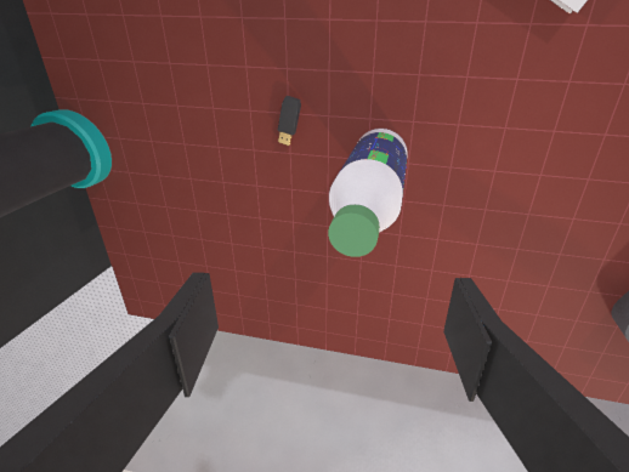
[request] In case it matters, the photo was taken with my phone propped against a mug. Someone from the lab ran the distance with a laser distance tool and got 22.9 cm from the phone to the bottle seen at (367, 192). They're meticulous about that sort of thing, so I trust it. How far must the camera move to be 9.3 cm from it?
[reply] 13.6 cm
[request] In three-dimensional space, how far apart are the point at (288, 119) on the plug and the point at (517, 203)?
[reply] 24.2 cm
